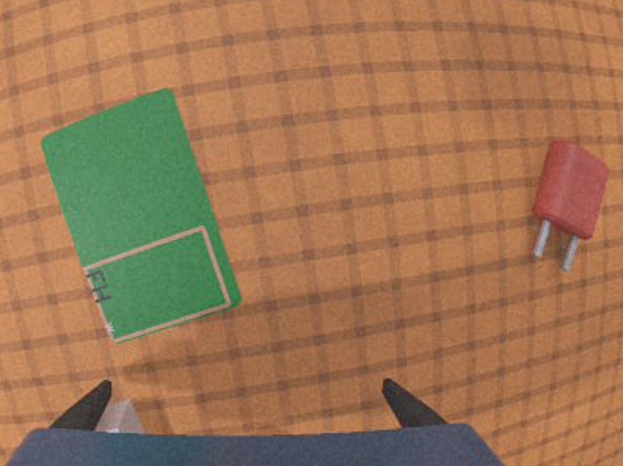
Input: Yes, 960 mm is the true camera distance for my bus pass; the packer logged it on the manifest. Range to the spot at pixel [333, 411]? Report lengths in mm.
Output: About 179 mm
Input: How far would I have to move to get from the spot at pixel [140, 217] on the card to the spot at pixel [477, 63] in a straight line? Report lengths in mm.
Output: About 149 mm
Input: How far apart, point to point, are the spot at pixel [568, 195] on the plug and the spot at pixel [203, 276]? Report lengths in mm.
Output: About 151 mm
